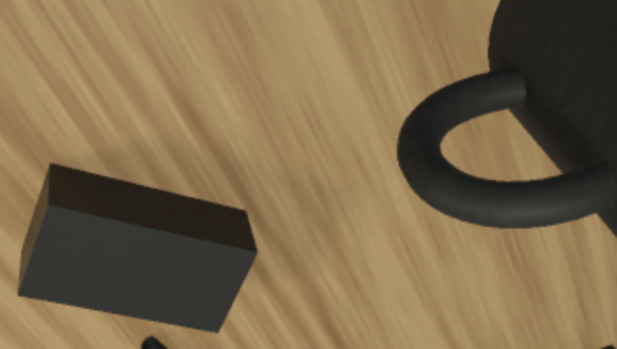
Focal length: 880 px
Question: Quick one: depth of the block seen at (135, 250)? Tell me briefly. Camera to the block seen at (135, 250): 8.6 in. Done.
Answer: Using the given value, 8.6 in.

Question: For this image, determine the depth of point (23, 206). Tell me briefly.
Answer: 8.9 in.

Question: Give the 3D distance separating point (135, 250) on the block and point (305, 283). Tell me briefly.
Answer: 2.5 in

